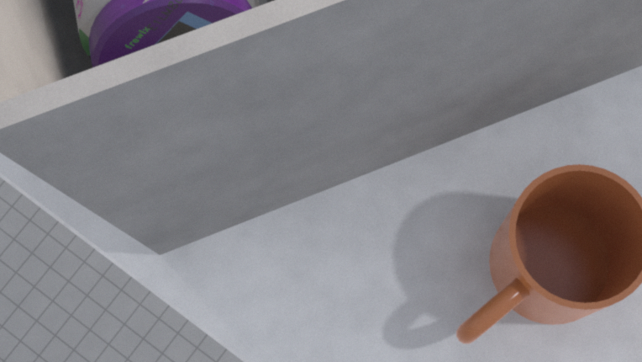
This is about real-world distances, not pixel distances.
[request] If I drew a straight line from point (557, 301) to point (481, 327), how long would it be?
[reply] 3.7 cm
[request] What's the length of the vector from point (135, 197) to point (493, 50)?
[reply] 16.5 cm
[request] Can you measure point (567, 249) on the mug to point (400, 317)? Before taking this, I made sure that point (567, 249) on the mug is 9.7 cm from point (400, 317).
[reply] 9.7 cm
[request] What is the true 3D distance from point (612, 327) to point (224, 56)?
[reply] 28 cm
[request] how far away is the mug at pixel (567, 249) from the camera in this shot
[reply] 46.6 cm
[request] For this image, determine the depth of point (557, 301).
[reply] 38.6 cm
